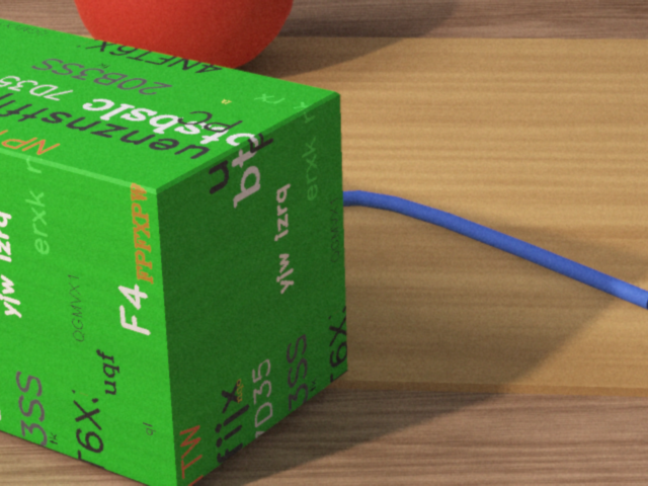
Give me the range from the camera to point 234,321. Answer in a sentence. The range from the camera to point 234,321 is 458 millimeters.
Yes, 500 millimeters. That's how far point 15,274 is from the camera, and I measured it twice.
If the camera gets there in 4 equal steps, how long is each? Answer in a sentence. Going by the figure you gave, it's 125 millimeters.
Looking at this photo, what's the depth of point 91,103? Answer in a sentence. In camera coordinates, point 91,103 has a depth of 513 millimeters.
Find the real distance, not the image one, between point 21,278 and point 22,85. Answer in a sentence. The 3D distance between point 21,278 and point 22,85 comes to 59 millimeters.
